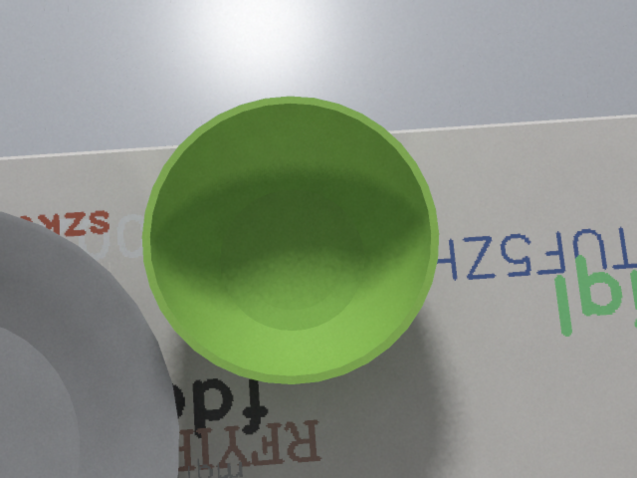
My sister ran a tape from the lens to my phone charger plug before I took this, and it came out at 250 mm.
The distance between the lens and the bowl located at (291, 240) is 429 mm.
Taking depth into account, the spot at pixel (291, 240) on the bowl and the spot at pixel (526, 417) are 119 mm apart.
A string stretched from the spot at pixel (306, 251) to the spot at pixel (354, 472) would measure 91 mm.
